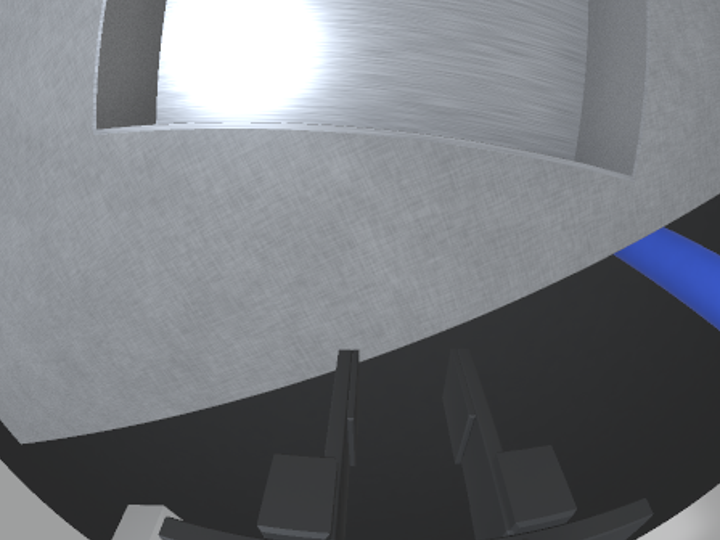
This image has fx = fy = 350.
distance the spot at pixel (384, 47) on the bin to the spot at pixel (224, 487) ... 74.2 inches
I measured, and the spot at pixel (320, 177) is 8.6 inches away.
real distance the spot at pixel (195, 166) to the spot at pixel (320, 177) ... 3.5 inches
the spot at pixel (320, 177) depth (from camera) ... 8.6 inches
